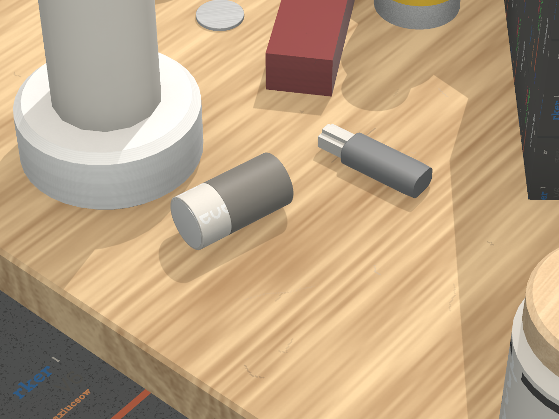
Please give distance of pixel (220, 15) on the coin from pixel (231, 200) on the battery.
16.6 cm
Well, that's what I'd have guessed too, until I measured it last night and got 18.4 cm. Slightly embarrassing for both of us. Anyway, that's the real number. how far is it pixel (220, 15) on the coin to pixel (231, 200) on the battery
18.4 cm
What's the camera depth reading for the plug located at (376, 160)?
80.6 cm
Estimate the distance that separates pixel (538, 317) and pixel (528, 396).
3.3 cm
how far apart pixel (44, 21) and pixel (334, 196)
17.1 cm
